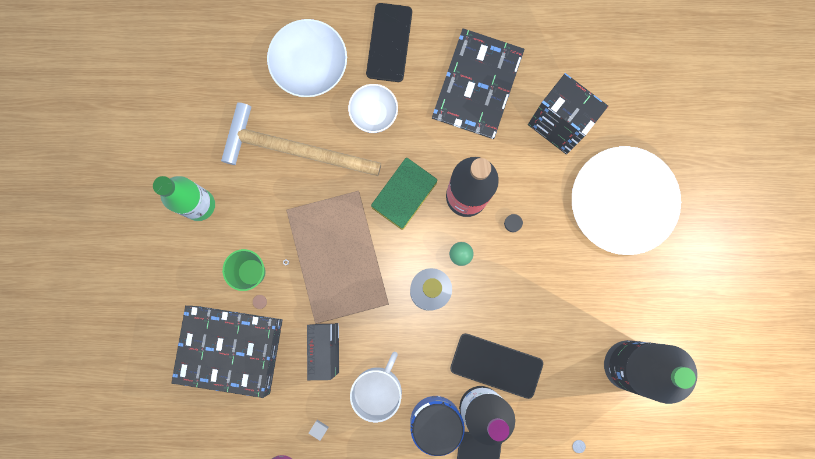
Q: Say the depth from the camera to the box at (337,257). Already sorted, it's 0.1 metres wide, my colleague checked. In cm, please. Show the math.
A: Actual size ≈ 10.0 cm (from the question)
Opposite edges: (301, 266), (373, 247)
Size in pixels = √((373 - 301)² + (266 - 247)²) = 74 px
Focal length ≈ 860 px
Distance from the camera = focal length · actual size / size in pixels = 860 · 10.0 / 74 = 116.2 cm
